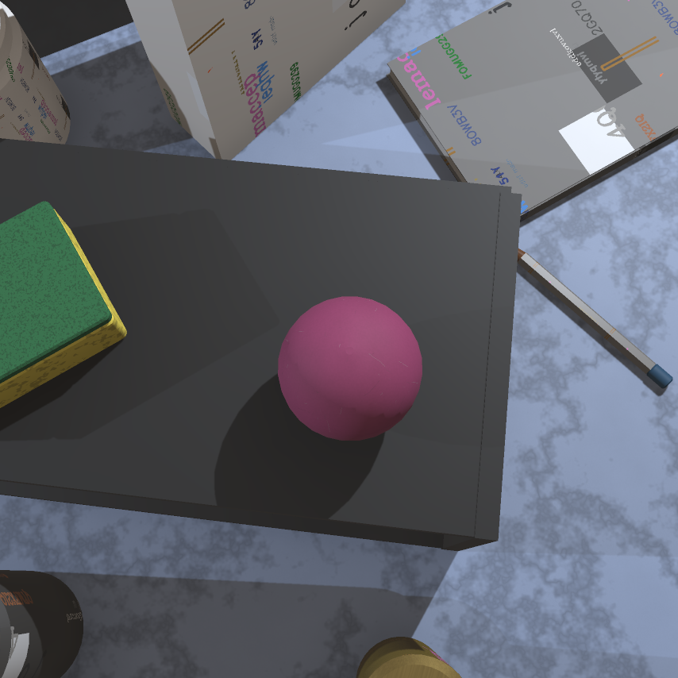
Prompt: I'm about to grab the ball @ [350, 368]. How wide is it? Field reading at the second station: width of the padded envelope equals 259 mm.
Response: 59 mm.

